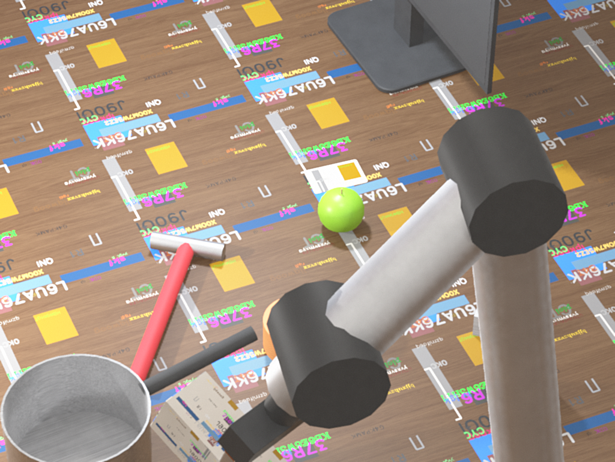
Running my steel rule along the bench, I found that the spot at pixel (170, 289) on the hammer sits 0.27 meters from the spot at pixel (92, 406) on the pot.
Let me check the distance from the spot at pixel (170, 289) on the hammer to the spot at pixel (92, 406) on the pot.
0.27 meters.
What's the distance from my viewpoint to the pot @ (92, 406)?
About 3.66 meters.
